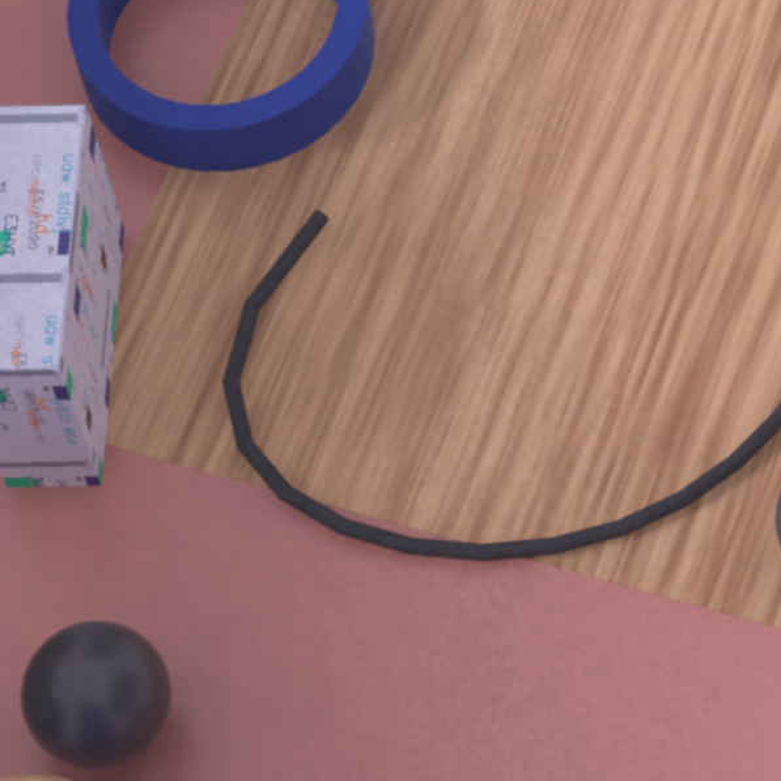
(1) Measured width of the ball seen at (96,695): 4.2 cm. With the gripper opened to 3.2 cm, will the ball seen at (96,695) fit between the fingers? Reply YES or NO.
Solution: NO
